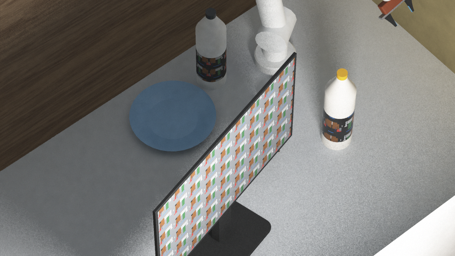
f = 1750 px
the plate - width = 0.25 m
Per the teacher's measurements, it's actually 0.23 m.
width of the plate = 0.23 m
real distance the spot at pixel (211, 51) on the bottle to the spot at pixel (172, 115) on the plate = 0.22 m
